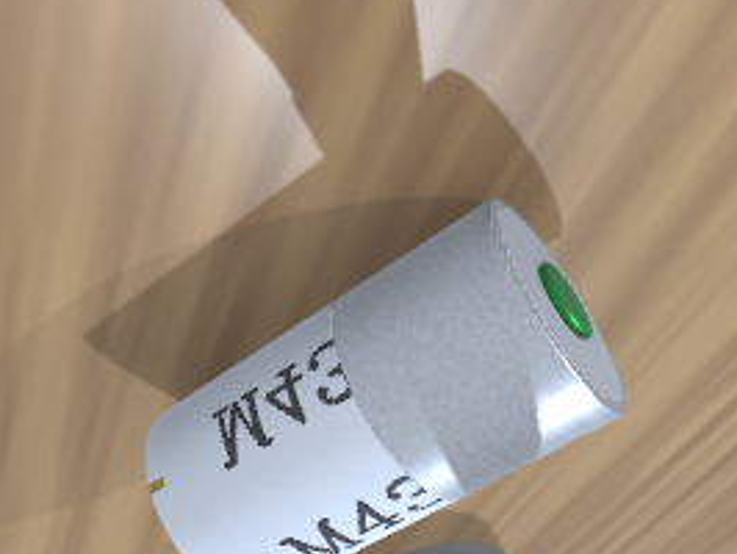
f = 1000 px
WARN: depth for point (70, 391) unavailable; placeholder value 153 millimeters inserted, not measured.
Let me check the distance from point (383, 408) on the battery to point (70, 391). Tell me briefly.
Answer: As the crow flies, point (383, 408) on the battery to point (70, 391) is 54 millimeters.
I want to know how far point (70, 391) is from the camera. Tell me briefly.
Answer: Point (70, 391) is at a depth of 151 millimeters.
